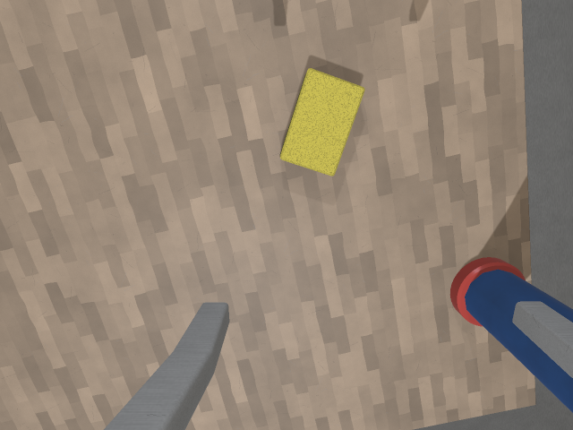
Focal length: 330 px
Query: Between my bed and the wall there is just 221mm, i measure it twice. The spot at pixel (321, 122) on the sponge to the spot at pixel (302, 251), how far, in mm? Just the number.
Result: 159
